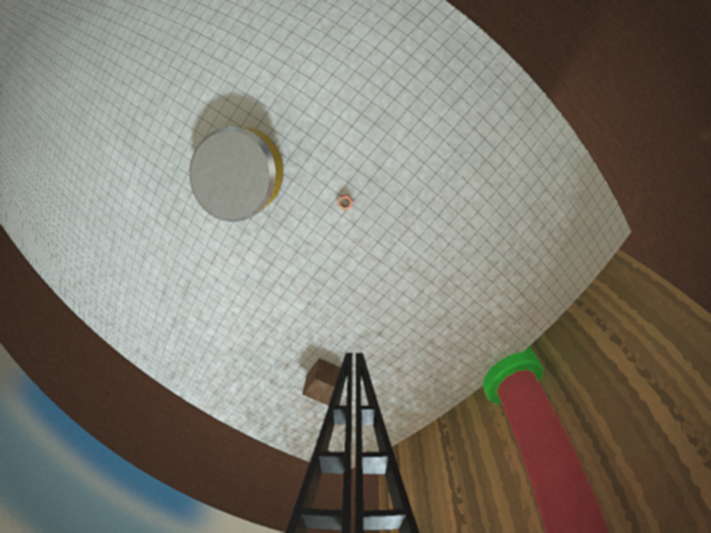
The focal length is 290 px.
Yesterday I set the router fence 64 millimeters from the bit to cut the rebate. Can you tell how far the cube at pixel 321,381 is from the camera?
Approximately 316 millimeters
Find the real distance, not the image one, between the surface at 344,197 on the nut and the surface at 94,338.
Approximately 2238 millimeters
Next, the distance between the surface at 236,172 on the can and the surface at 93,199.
Approximately 243 millimeters
